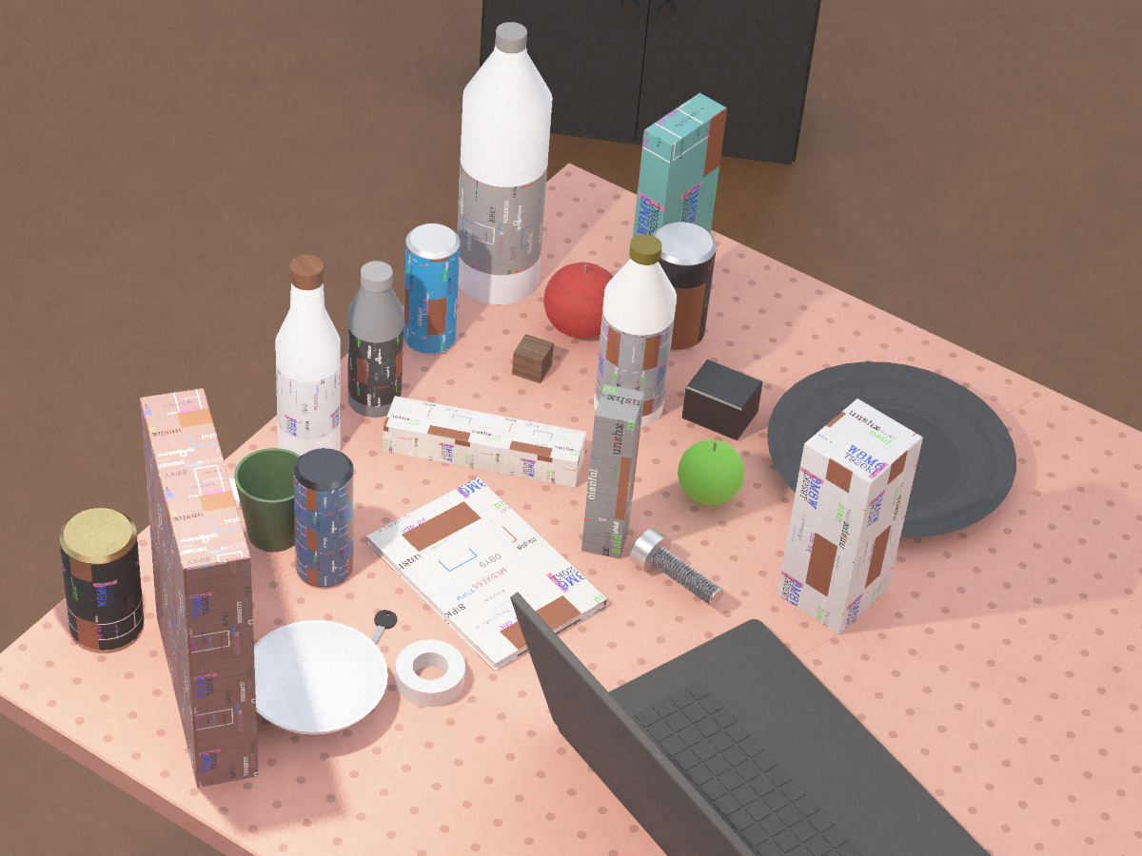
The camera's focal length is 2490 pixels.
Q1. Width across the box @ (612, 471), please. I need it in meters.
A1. around 0.04 metres

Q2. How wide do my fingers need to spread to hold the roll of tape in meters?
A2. around 0.06 metres

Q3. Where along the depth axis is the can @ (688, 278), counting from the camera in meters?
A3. around 2.47 metres

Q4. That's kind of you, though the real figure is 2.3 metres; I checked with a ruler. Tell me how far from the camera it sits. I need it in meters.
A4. 2.3 metres

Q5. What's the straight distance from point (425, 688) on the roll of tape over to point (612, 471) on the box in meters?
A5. around 0.24 metres

